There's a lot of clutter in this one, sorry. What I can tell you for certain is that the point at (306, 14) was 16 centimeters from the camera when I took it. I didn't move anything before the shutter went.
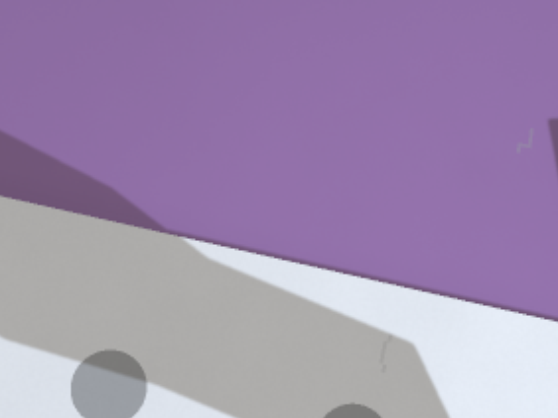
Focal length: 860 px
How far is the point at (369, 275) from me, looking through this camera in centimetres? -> The depth is 14.8 centimeters.
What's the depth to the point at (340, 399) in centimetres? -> 14.1 centimeters.
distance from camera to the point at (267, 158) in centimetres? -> 15.3 centimeters from the camera.
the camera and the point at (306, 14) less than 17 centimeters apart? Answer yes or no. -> yes
